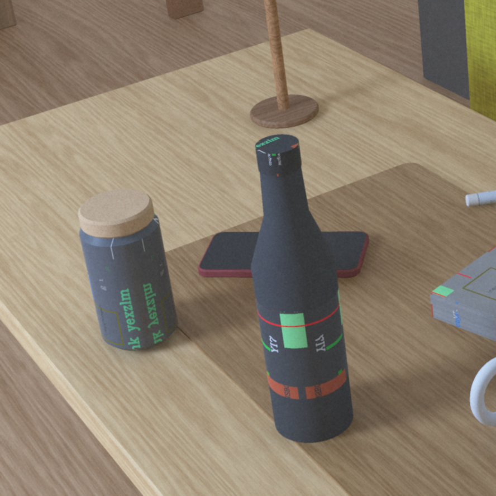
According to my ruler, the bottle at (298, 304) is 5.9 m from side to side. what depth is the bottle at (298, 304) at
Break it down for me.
5.9 m can't be right, so I'll go by the picture.
Real span: about 5.9 cm
Endpoints: (254, 293), (337, 283)
Apparent span = sqrt((337 - 254)^2 + (293 - 283)^2) = 84 px
Focal length: about 1380 px
Depth = focal length * real span / apparent span = 1380 * 5.9 / 84 = 96.9 cm
